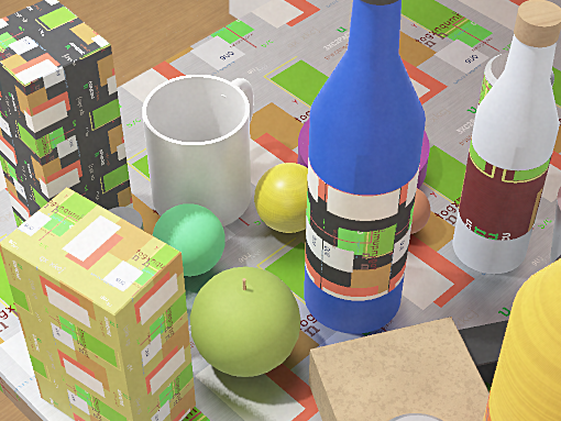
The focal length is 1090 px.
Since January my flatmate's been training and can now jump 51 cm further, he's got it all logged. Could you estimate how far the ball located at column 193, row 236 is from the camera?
It's about 82.4 cm away.

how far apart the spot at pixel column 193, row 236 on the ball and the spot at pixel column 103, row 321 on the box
roughly 19.4 cm

